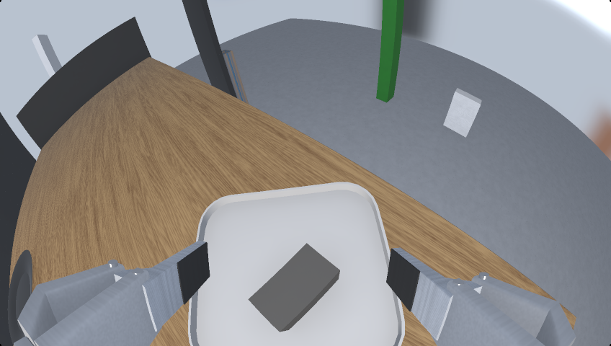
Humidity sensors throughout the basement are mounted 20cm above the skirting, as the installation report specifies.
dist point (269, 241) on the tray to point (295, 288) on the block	7.1cm
